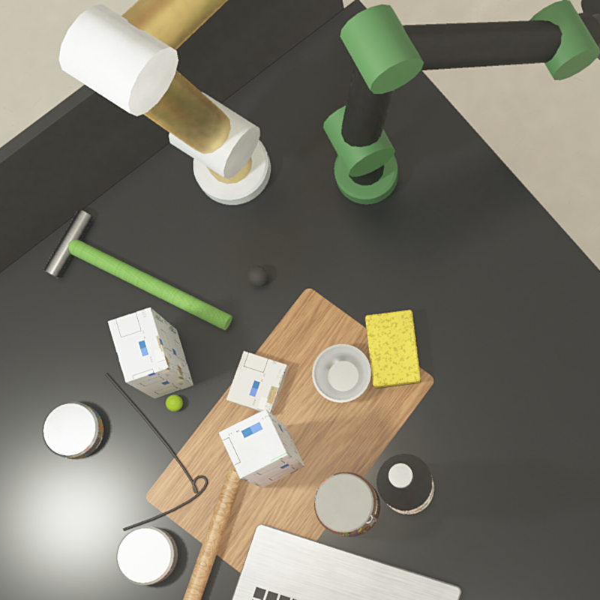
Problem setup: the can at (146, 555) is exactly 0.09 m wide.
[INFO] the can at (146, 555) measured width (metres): 0.09
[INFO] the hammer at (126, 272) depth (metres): 1.93
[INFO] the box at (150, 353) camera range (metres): 1.75
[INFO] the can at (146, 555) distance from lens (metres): 1.82
